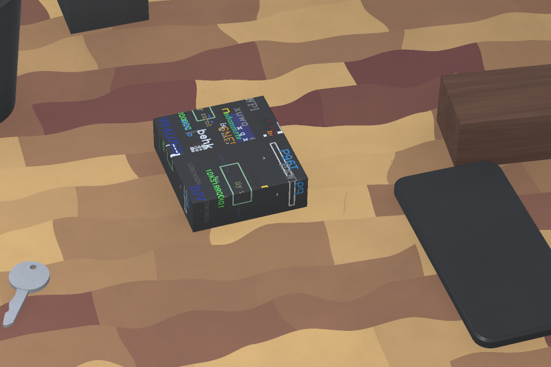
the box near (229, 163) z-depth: 109 cm
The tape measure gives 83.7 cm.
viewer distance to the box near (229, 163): 83.7 cm
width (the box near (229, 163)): 6.1 cm
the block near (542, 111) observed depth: 85.5 cm
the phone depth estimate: 81.5 cm
